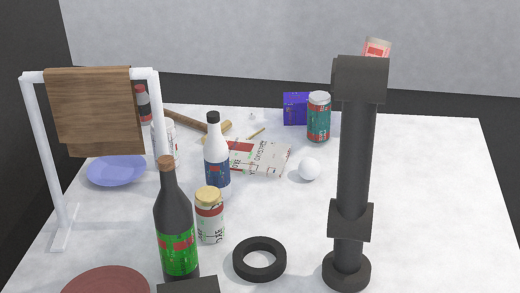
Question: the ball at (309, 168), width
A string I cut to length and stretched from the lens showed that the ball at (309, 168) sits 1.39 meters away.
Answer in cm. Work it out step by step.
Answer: Depth ≈ 139.0 cm (from the question)
Opposite edges: (298, 168), (320, 168)
Apparent size = 320 − 298 = 22 px
Focal length ≈ 600 px
Actual size = depth × apparent size / focal length = 139.0 × 22 / 600 = 5.1 cm
